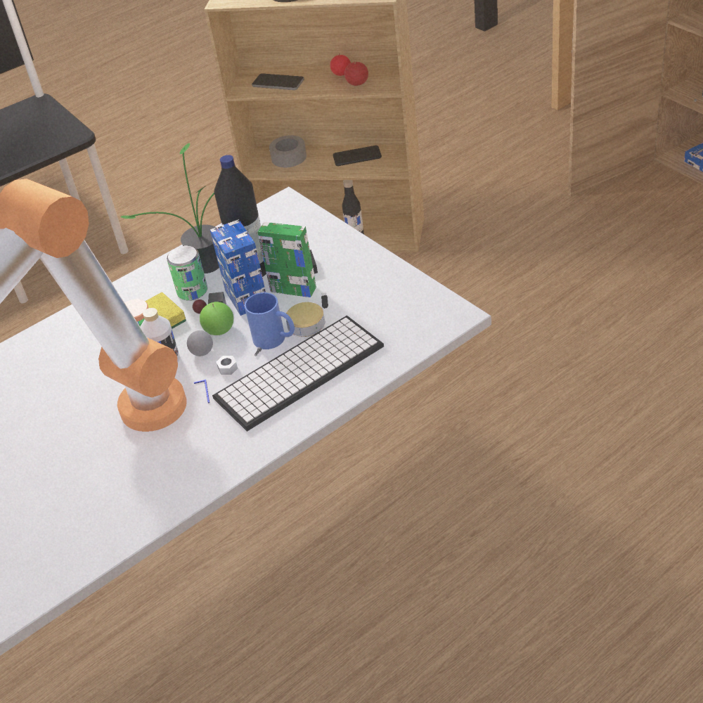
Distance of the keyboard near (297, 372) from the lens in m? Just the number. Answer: 2.24
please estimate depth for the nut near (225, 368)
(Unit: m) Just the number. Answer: 2.27
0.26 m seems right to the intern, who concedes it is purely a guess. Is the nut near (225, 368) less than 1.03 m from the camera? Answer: No.
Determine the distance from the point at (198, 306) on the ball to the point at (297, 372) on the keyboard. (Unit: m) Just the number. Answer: 0.33
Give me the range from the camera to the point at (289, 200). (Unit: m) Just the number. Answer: 2.74
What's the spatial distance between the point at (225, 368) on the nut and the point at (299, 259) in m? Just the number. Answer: 0.3
